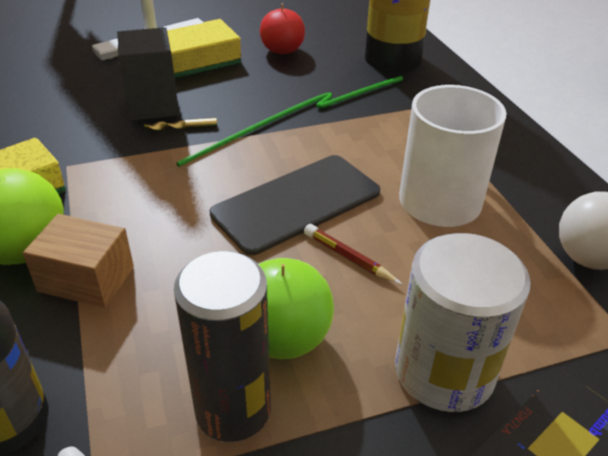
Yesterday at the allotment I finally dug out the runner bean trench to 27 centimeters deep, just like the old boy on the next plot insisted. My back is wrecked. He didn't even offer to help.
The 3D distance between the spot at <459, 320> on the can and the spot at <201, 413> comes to 17.6 centimeters.
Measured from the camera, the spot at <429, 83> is 81.5 centimeters away.
